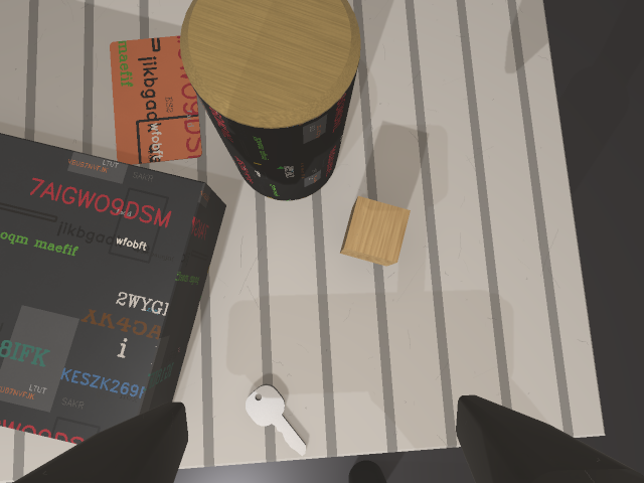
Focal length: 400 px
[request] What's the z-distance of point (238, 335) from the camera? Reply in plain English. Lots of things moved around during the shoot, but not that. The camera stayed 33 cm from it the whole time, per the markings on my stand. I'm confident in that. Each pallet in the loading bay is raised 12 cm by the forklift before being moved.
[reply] The camera depth at point (238, 335) is 33 cm.
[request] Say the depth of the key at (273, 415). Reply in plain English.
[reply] The distance from the camera to the key at (273, 415) is 31.8 cm.
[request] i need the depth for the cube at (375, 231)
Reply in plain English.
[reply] The distance from the camera to the cube at (375, 231) is 30.3 cm.
